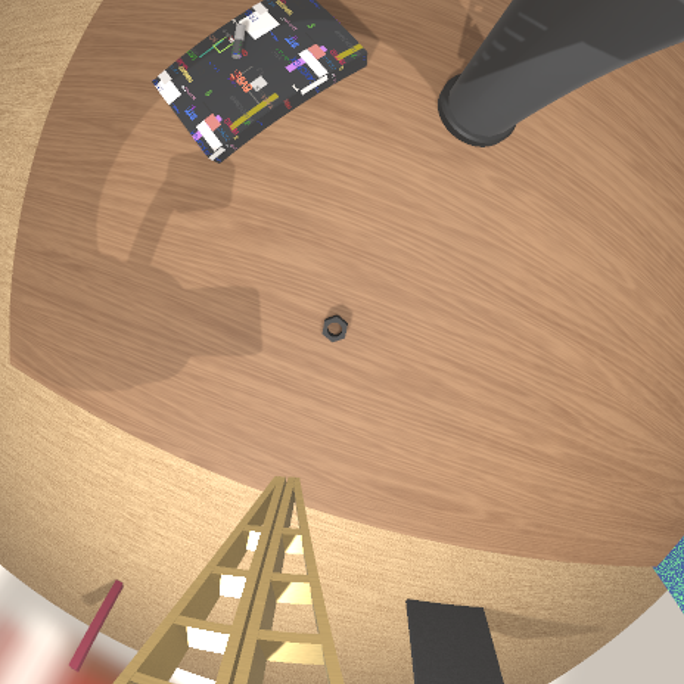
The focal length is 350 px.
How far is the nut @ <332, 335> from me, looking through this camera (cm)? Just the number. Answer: 39.3
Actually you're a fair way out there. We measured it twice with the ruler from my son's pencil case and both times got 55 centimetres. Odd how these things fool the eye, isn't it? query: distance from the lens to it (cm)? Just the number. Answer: 55
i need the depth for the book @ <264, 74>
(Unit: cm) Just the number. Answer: 40.6
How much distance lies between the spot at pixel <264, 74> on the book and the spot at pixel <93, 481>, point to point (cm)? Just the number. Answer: 310.3
